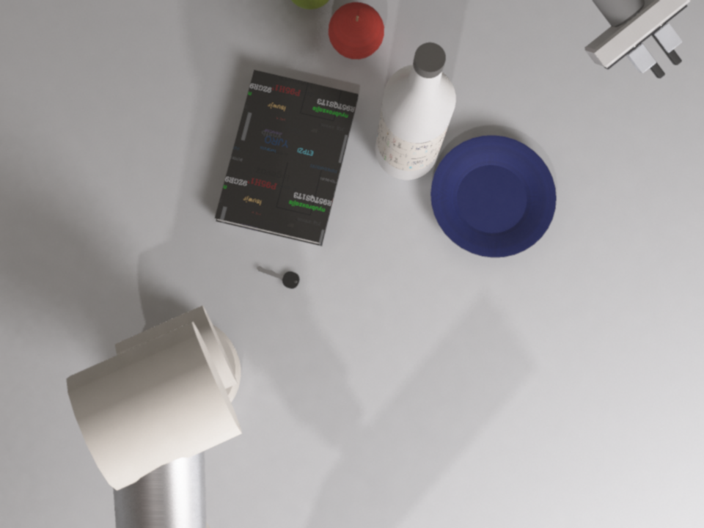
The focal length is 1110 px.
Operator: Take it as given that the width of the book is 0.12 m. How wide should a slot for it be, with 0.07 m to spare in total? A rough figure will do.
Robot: 0.19 m.
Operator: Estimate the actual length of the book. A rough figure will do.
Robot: Roughly 0.18 m.
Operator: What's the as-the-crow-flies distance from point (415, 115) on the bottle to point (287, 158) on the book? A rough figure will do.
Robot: Roughly 0.22 m.
